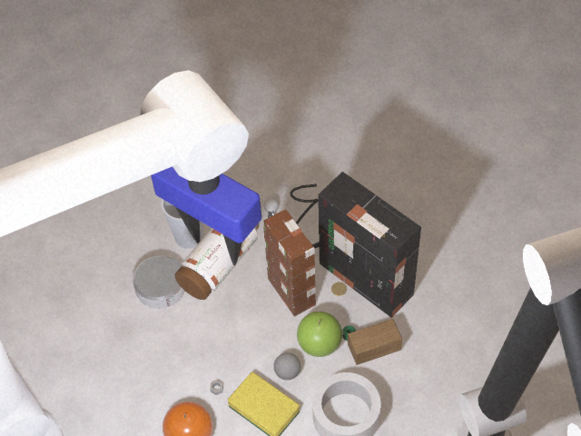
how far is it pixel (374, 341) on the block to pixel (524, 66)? 2.2 ft
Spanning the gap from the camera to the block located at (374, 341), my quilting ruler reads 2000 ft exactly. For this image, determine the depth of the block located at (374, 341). I think there's been a mix-up: it looks like 6.4 ft, not 2000 ft.
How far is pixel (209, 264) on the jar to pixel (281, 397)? 0.9 ft
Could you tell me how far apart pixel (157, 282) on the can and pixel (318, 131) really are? 1.4 ft
